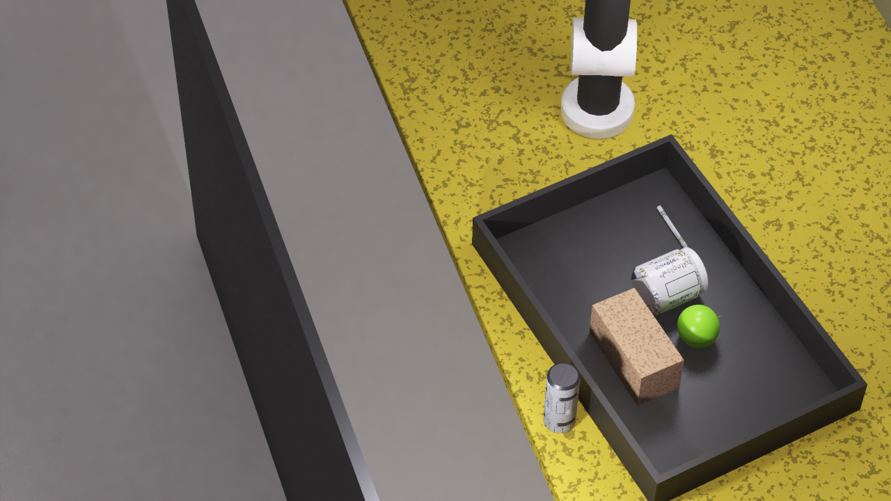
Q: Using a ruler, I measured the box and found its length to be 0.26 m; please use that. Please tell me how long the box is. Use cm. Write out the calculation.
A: Actual size: about 26.0 cm (from the question)
So the length is 26.0 cm.
